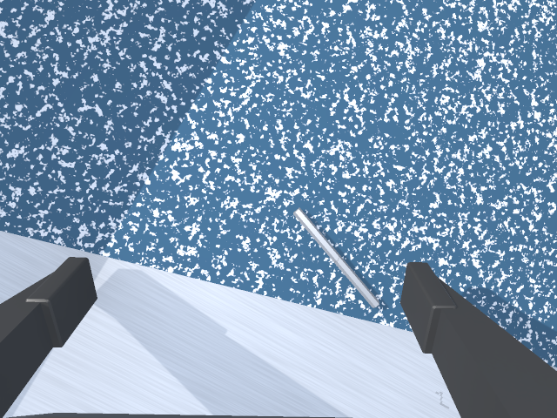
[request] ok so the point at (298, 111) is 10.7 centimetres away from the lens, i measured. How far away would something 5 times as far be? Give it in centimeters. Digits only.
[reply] 53.5
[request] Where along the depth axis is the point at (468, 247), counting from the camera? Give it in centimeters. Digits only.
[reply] 11.3
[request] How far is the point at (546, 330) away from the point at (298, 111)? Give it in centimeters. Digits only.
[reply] 10.2
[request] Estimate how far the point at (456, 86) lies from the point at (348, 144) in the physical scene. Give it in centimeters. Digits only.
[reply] 3.8
